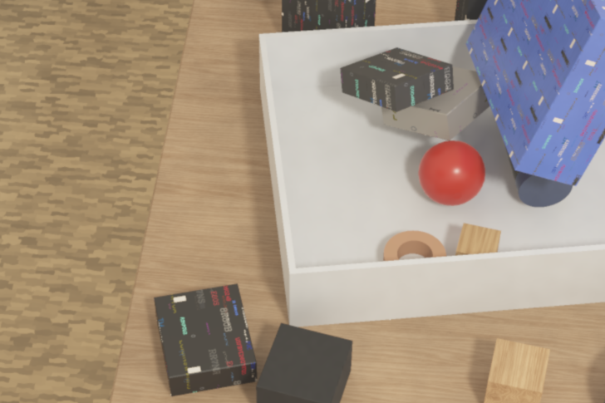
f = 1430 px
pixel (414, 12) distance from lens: 153 centimetres.
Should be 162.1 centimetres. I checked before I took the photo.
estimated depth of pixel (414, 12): 162.1 centimetres.
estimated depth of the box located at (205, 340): 127.9 centimetres.
